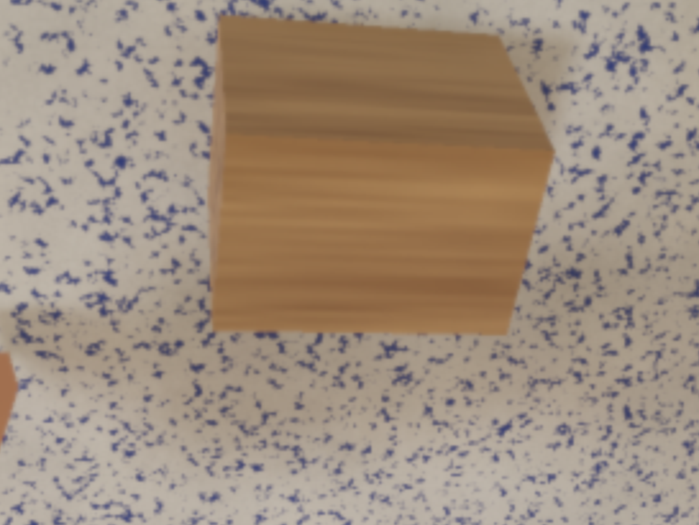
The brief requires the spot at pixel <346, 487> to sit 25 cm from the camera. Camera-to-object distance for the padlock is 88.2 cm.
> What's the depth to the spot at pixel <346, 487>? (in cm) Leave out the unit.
21.3
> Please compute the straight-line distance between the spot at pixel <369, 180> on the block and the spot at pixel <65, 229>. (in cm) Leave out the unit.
5.8
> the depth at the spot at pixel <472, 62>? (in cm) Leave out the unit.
15.2
